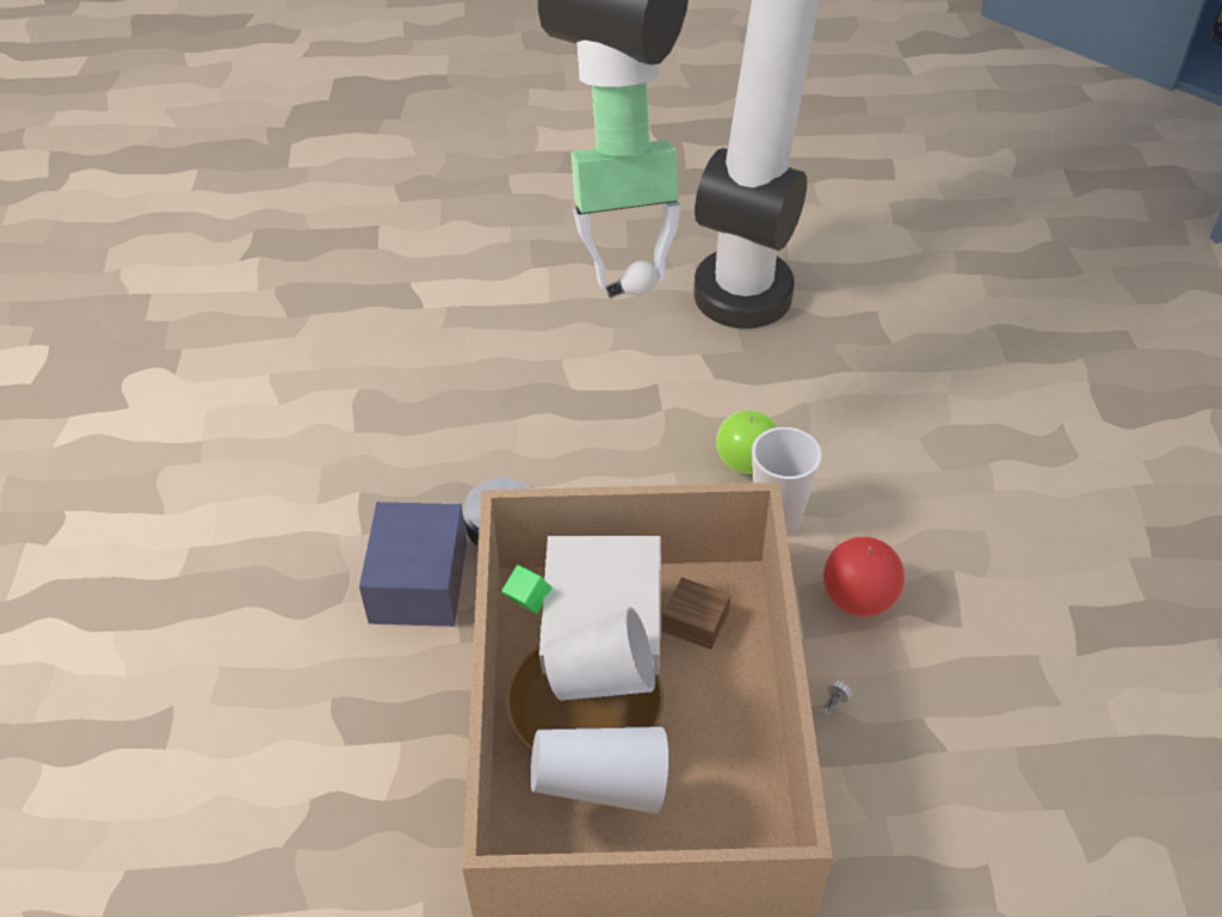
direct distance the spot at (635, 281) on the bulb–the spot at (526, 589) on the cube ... 12.6 inches.
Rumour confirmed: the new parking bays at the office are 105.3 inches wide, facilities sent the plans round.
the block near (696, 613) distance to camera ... 53.5 inches.
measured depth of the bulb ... 52.3 inches.
